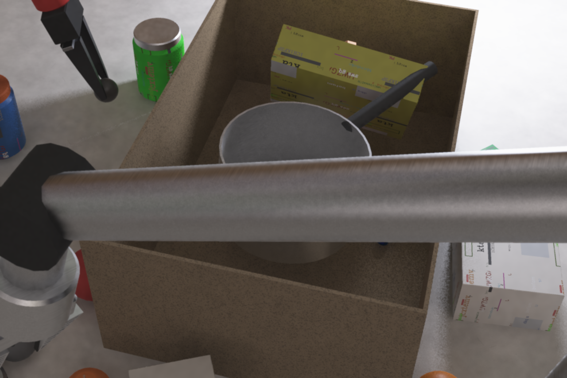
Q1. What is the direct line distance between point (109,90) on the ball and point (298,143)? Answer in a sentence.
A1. A straight line from point (109,90) on the ball to point (298,143) would be 0.343 m long.

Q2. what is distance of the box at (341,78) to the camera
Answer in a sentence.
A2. The camera is separated from the box at (341,78) by 1.207 m.

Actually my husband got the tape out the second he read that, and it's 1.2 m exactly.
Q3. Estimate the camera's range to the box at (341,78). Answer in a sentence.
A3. The depth of the box at (341,78) is 1.2 m.

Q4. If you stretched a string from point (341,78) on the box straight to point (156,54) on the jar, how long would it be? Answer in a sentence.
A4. From point (341,78) on the box to point (156,54) on the jar it is 0.357 m.

